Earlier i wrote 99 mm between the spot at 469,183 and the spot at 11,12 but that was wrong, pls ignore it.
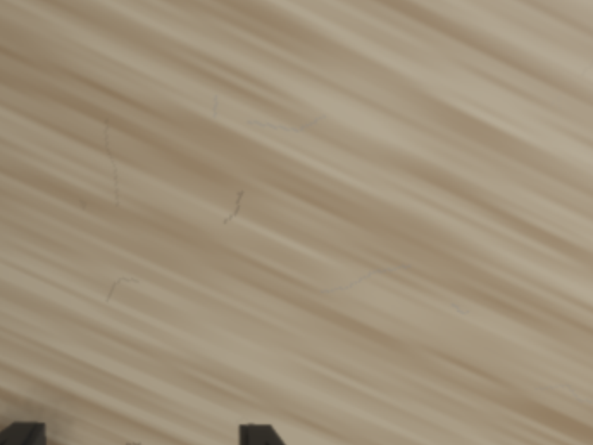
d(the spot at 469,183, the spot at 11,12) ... 118 mm
